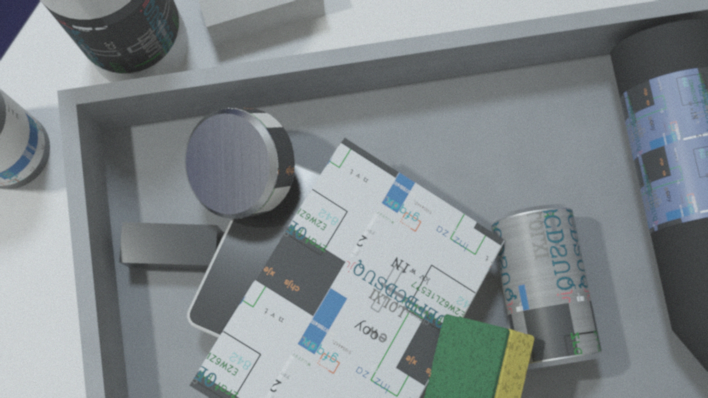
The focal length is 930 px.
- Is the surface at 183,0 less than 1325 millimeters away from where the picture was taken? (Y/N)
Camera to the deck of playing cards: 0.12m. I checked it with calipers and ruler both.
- Y
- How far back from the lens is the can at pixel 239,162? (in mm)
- about 708 millimeters
